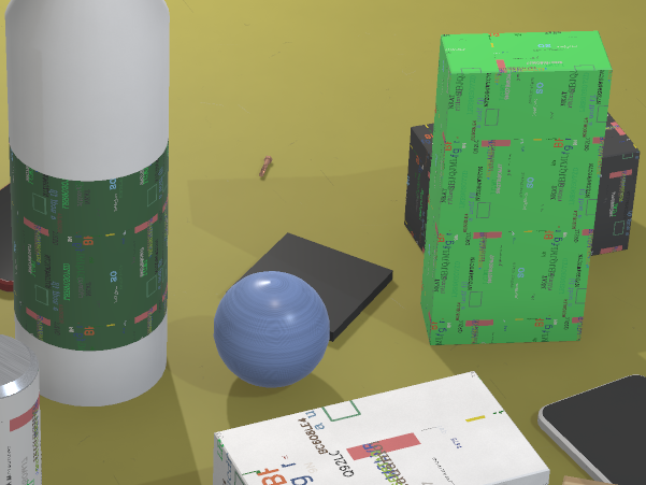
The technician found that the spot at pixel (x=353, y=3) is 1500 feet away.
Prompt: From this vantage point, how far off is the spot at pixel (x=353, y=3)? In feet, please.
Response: 1500 feet can't be right. It looks like about 6.3 feet.

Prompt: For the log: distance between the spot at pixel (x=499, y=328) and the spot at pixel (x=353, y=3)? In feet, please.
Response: Approx. 1.3 feet

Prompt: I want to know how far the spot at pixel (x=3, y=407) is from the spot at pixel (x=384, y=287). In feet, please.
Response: Approx. 1.2 feet

